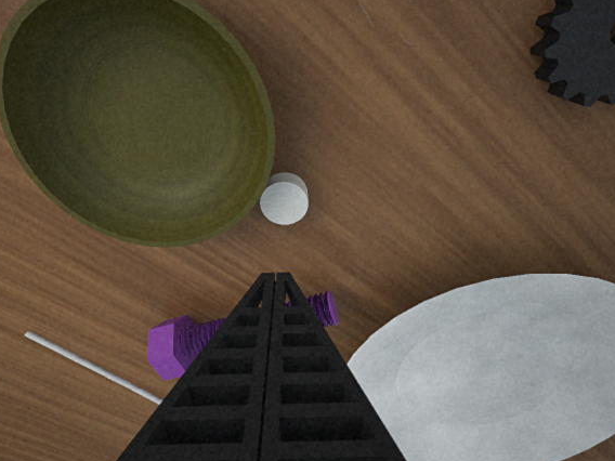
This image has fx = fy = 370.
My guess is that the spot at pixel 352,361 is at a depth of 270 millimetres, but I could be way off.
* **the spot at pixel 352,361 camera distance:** 225 millimetres
